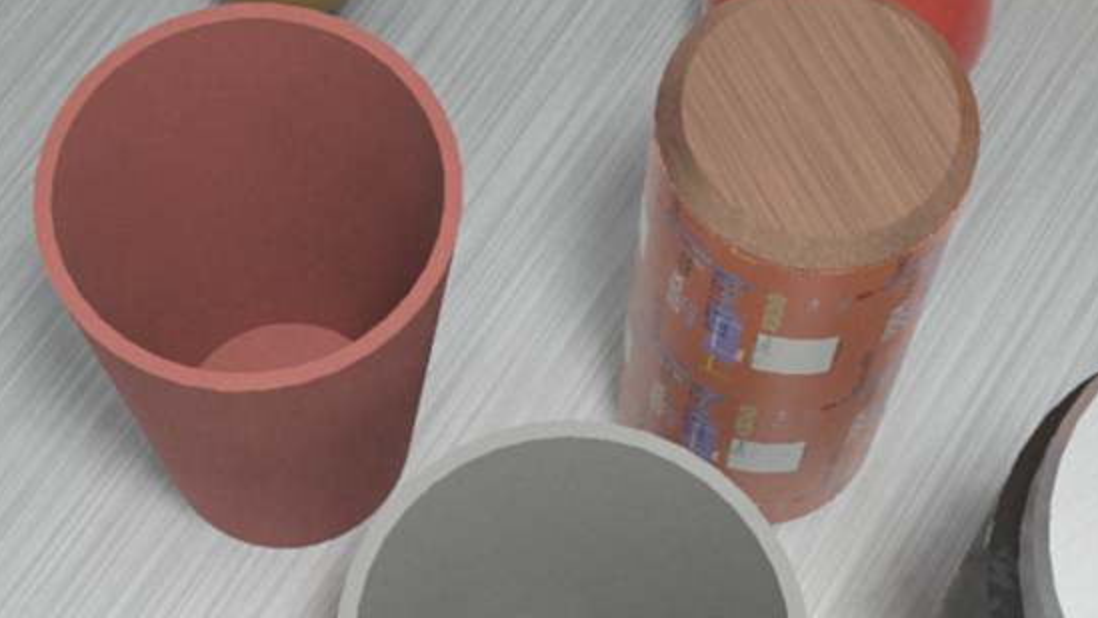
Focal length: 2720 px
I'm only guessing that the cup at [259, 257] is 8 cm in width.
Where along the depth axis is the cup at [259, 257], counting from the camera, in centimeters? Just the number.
53.7

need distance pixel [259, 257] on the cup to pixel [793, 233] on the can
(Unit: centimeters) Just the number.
14.4

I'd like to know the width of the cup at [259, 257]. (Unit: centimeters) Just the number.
6.9

